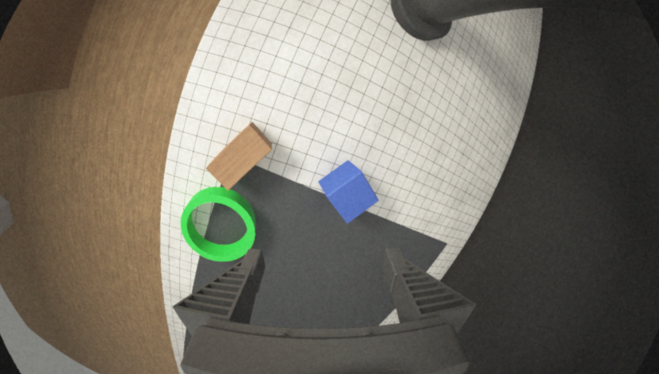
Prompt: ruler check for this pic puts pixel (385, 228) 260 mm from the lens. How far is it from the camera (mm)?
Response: 260 mm.

